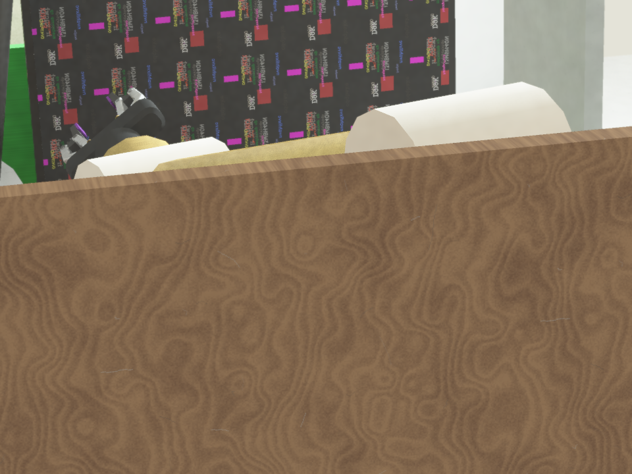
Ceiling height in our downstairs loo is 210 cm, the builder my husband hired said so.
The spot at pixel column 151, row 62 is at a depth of 200.4 cm.
